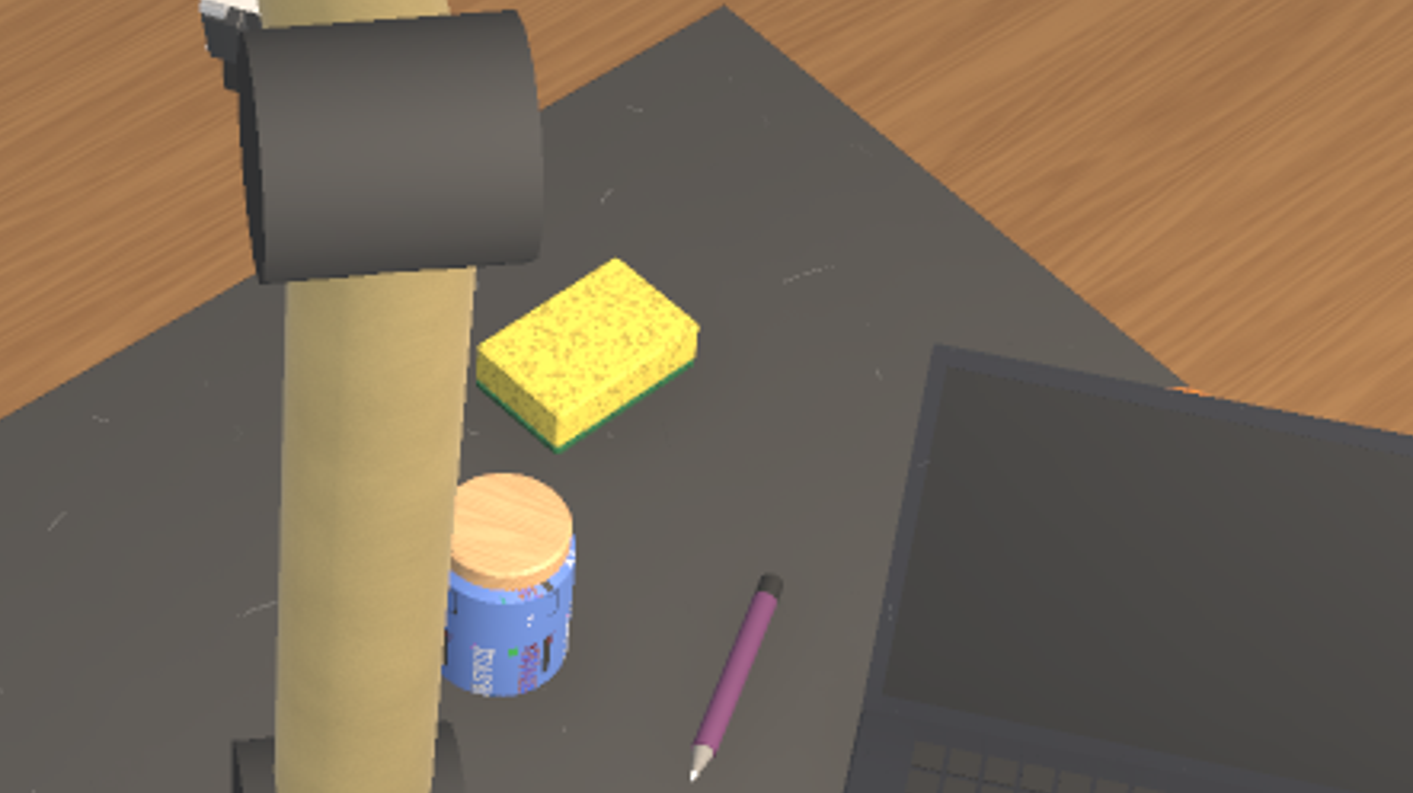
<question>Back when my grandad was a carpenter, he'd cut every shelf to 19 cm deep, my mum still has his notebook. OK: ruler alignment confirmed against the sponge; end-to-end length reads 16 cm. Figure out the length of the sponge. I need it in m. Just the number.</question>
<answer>0.16</answer>
